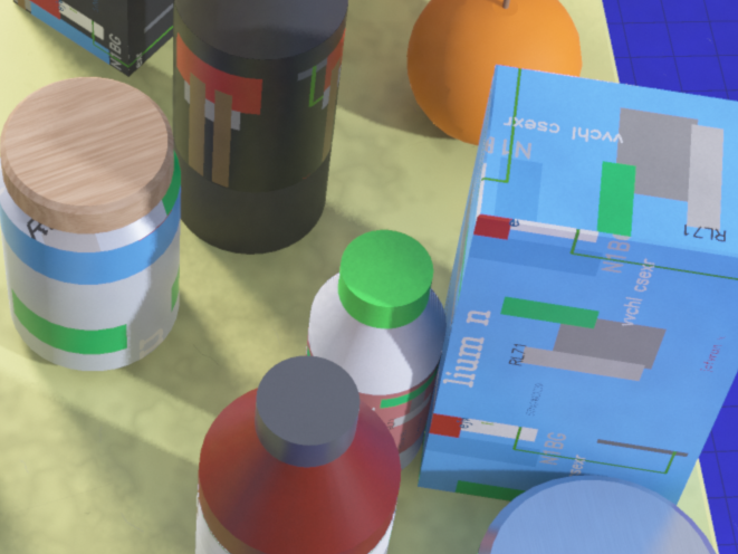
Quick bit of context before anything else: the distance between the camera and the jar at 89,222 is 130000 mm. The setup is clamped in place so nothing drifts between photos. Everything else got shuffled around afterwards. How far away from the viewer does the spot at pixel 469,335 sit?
637 mm

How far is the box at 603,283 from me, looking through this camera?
605 mm

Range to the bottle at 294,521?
596 mm

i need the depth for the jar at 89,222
130000 mm can't be right. It looks like about 659 mm.

